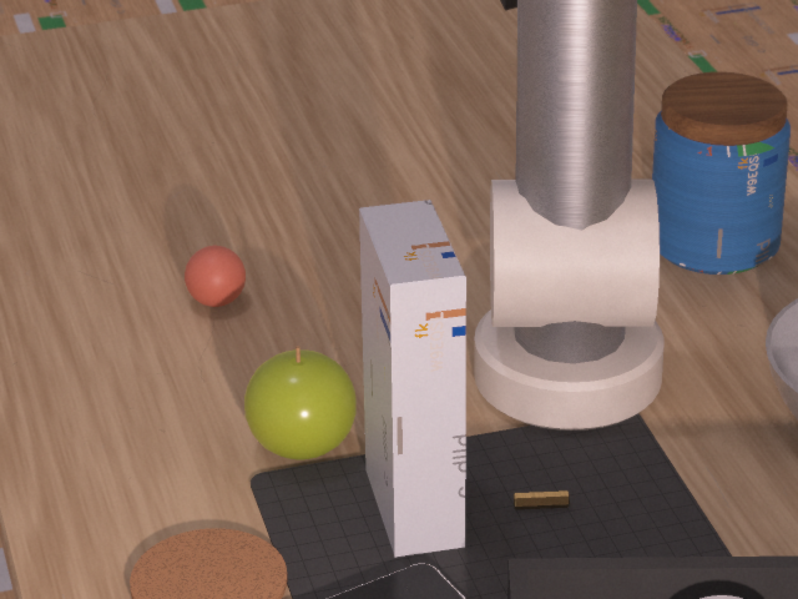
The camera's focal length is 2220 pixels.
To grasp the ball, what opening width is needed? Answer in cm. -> My estimate is 3.9 centimeters.
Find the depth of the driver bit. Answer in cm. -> I'd estimate 126.9 centimeters.
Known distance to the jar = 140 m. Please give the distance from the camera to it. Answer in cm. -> I think there's been a mix-up: it looks like 144.5 centimeters, not 140 m.
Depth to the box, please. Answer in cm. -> I'd estimate 117.5 centimeters.
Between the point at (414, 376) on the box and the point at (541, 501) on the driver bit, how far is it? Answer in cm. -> They're about 14.1 centimeters apart.
